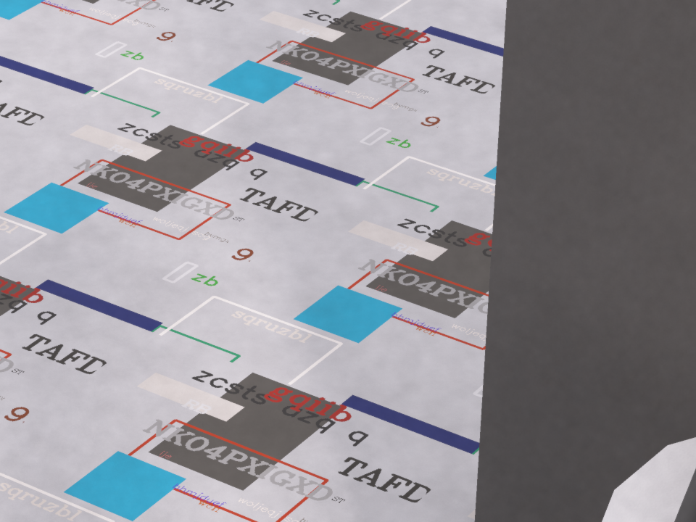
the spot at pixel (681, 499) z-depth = 784mm
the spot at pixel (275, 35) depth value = 3240mm
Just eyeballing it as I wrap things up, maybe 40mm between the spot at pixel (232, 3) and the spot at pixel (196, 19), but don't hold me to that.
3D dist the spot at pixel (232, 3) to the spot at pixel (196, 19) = 62mm
